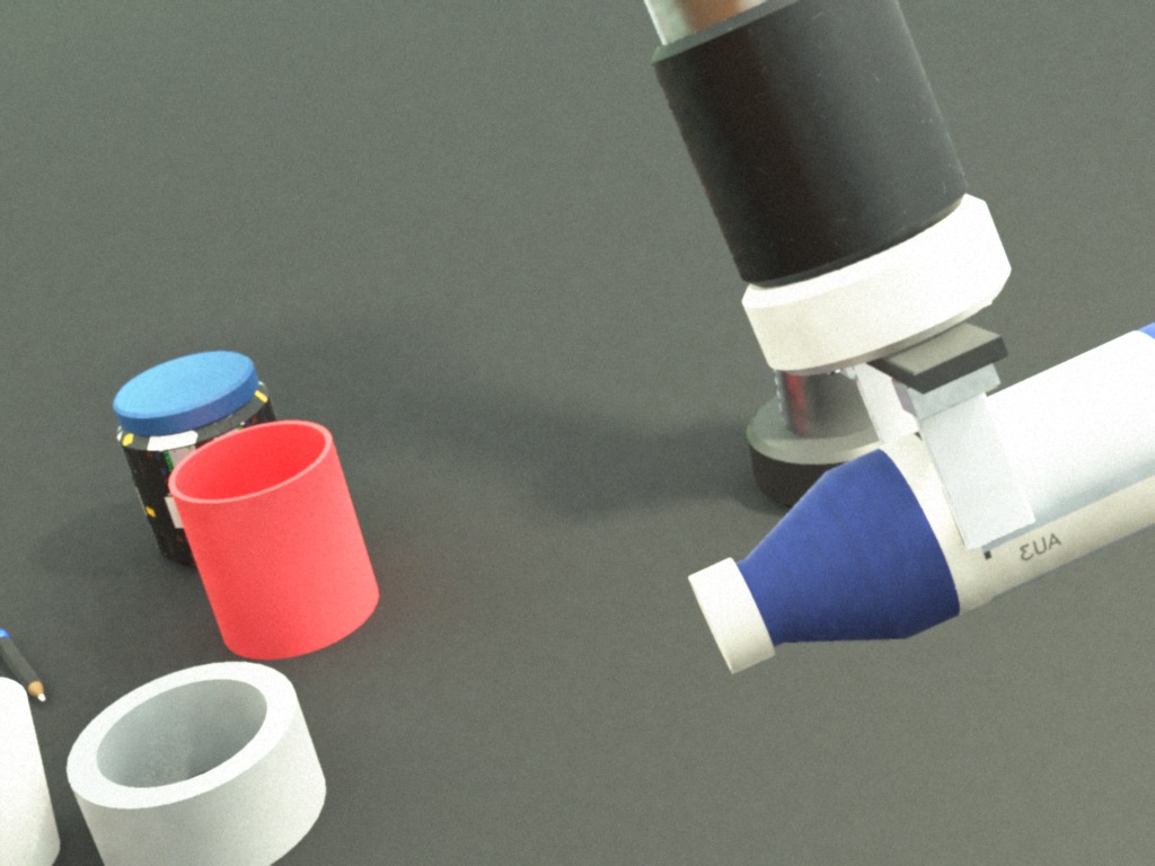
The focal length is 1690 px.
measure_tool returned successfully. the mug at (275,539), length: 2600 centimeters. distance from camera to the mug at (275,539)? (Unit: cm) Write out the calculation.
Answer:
2600 centimeters can't be right, so I'll go by the picture.
Physical span ≈ 12.4 cm
Edge pixels: (240, 431), (312, 649)
Apparent span = sqrt((312 - 240)^2 + (649 - 431)^2) = 230 px
Depth = focal length * physical span / apparent span = 1690 * 12.4 / 230 = 91.1 cm
